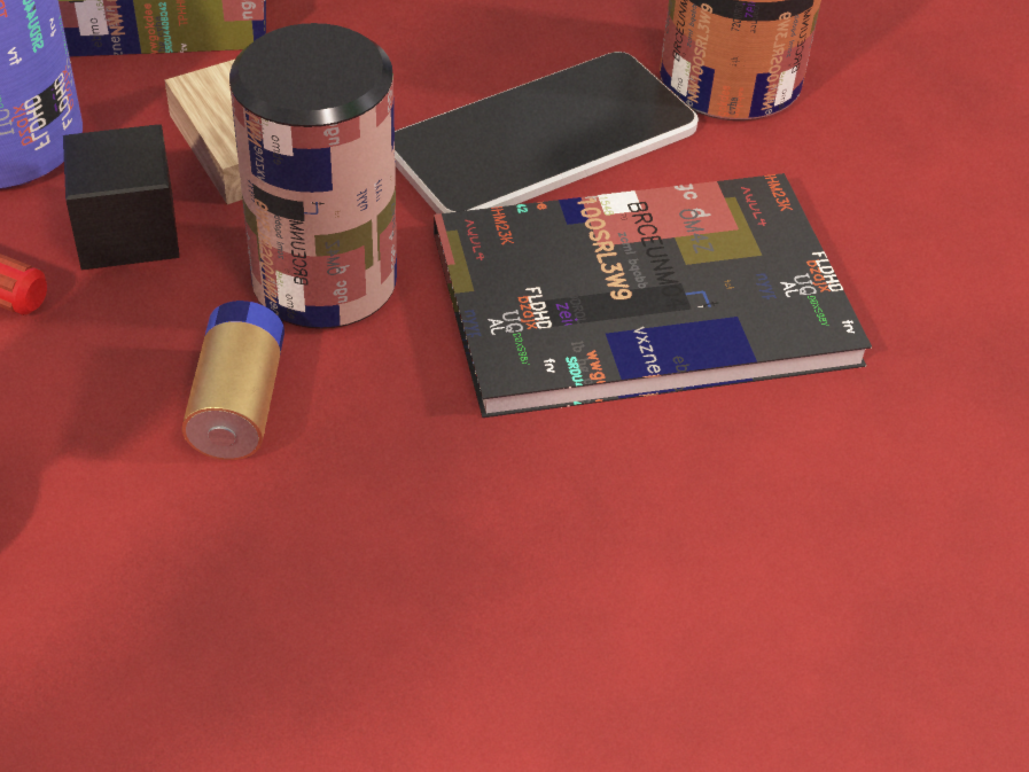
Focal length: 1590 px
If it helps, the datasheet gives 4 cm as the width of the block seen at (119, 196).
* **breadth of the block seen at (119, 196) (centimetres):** 4
